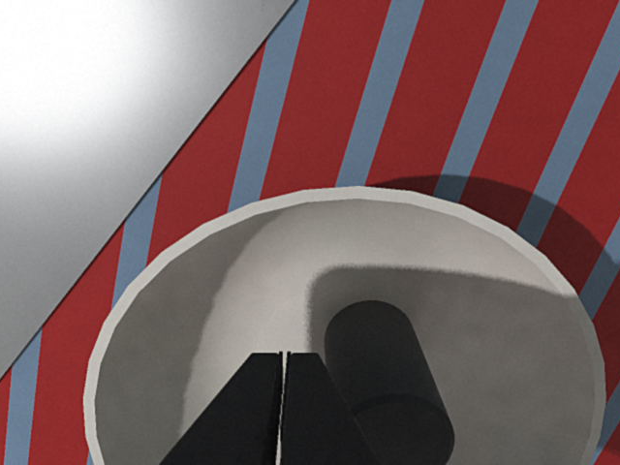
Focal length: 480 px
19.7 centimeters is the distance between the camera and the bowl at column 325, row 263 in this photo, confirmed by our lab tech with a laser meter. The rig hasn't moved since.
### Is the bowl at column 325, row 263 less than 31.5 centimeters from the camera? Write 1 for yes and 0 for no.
1

